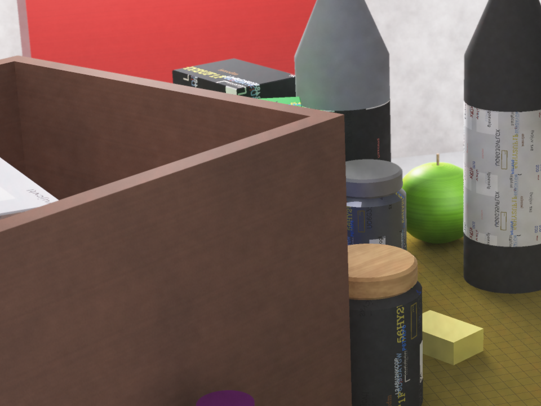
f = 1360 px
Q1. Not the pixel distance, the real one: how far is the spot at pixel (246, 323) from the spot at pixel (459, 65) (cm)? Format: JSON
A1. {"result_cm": 296.9}

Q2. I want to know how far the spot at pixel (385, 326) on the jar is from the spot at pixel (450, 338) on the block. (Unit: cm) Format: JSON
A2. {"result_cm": 12.8}

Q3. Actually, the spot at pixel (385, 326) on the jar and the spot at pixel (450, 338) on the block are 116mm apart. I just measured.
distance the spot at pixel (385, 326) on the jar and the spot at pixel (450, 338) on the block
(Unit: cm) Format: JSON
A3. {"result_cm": 11.6}

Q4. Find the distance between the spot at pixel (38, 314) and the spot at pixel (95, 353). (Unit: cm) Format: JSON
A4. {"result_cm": 4}

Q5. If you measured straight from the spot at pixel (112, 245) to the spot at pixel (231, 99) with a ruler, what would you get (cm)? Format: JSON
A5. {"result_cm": 17.2}

